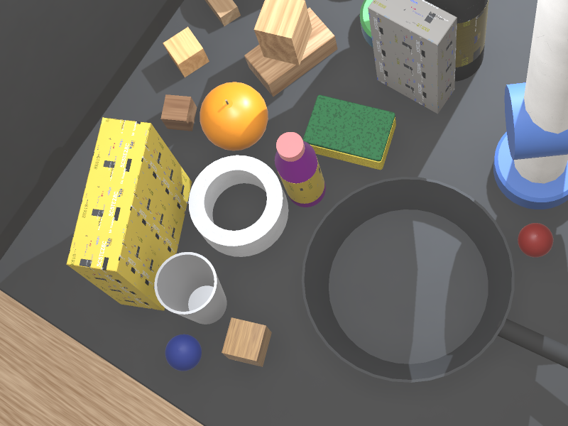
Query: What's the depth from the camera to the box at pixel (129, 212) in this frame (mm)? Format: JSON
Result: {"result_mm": 1058}
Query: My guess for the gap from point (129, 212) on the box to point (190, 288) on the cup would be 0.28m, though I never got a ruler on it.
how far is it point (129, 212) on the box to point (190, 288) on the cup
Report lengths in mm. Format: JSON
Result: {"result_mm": 183}
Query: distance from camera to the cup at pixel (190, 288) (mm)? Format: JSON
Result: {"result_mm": 1208}
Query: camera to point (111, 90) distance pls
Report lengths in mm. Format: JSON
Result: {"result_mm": 1748}
